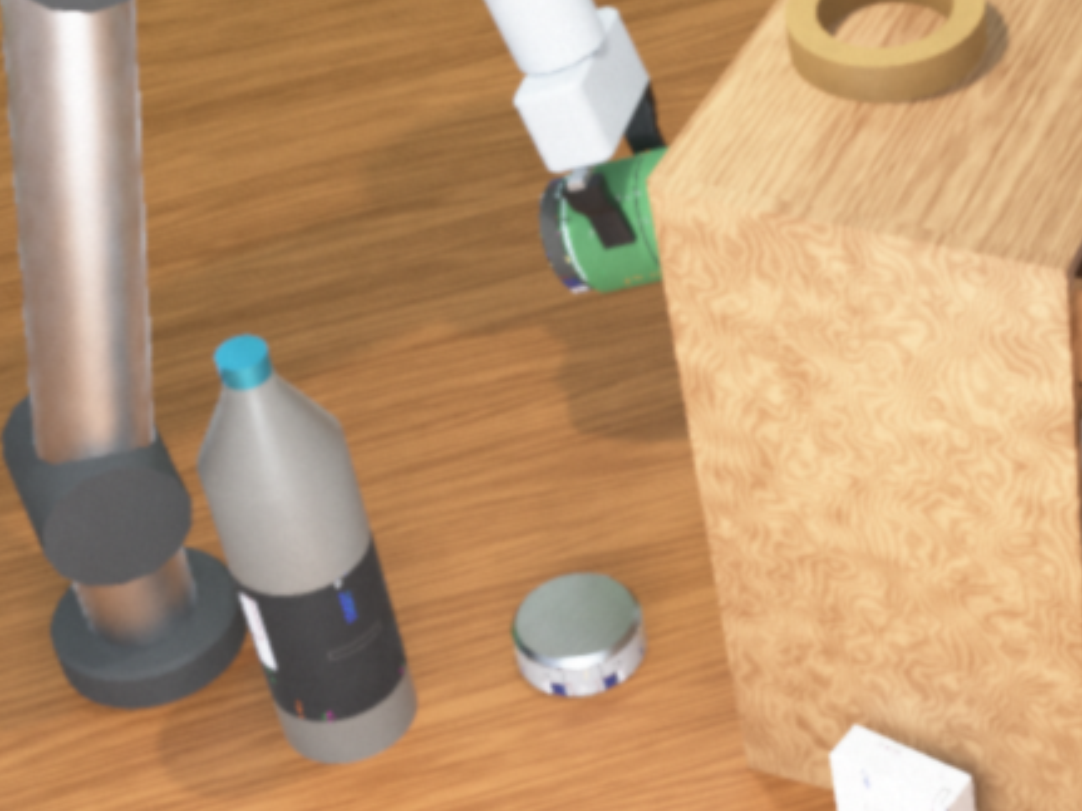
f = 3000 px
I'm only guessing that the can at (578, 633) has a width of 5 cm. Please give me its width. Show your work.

Depth ~ 193.3 cm
Edges: (514, 647), (642, 622)
Apparent size = sqrt((642 - 514)**2 + (647 - 622)**2) = 130 px
Actual size = depth * apparent size / focal length = 193.3 * 130 / 3000 = 8.4 cm
